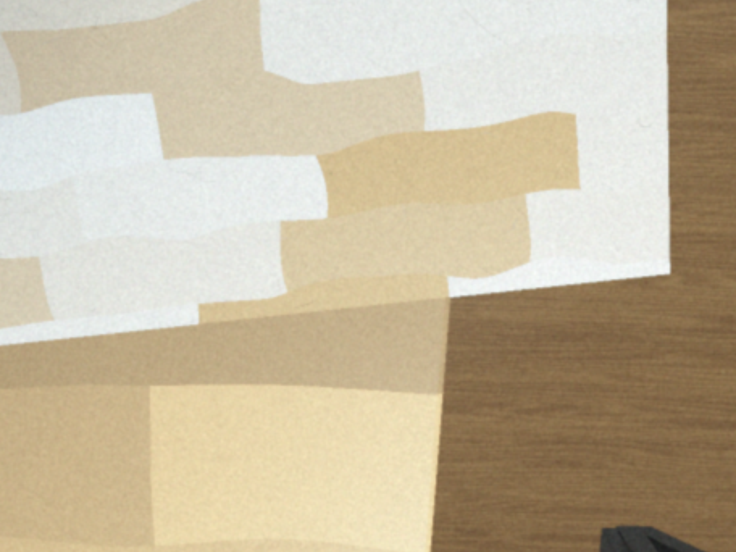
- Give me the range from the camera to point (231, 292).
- Around 0.327 m.
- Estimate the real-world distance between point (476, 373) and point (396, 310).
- Around 1.022 m.
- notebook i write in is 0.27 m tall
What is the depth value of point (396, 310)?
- Around 0.332 m.
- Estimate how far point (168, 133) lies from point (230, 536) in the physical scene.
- Around 0.138 m.
